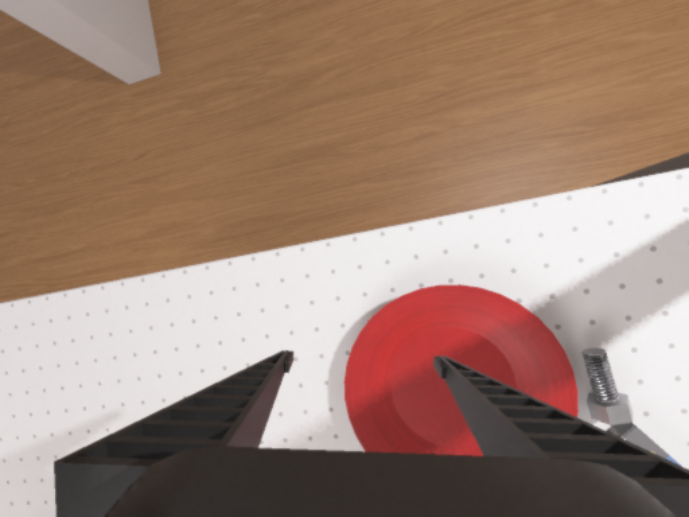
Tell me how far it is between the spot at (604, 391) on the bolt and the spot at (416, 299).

0.19 m

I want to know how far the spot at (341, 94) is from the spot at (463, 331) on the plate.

0.964 m

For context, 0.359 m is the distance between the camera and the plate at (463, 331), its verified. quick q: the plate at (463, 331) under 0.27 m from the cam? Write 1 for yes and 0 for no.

0

